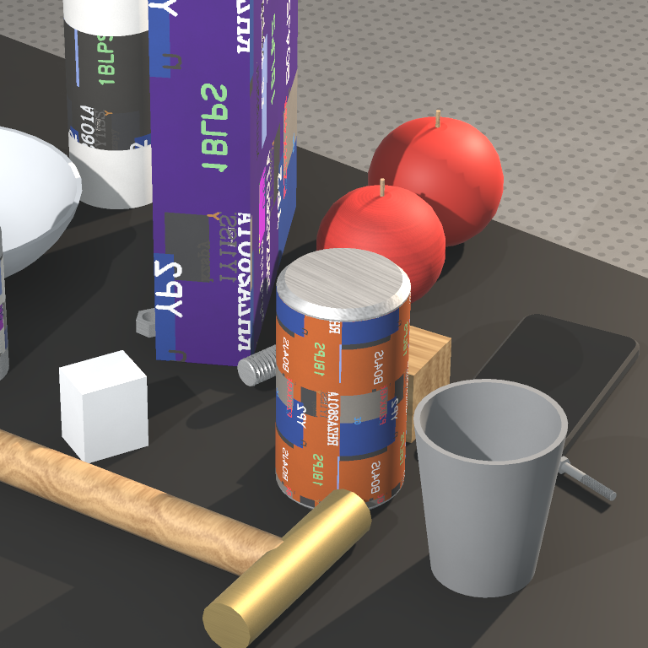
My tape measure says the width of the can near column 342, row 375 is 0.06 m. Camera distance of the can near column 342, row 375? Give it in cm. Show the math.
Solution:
Actual size ≈ 6.0 cm (from the question)
Edge pixels: (276, 378), (407, 379)
Size in the image = √((407 - 276)² + (379 - 378)²) = 131 px
Focal length ≈ 2770 px
Depth = focal length × actual size / size in the image = 2770 × 6.0 / 131 = 126.9 cm
